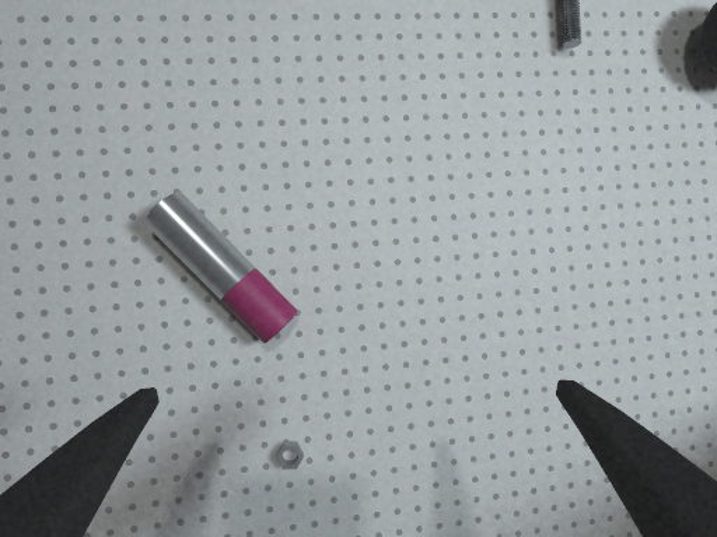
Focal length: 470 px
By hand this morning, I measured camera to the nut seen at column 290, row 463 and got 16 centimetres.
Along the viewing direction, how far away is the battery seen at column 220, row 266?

About 14.6 centimetres

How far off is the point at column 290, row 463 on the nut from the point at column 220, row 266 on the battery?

About 7.2 centimetres

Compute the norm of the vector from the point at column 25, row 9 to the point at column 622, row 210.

About 22.2 centimetres

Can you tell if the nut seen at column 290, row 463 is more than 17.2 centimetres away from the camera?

No

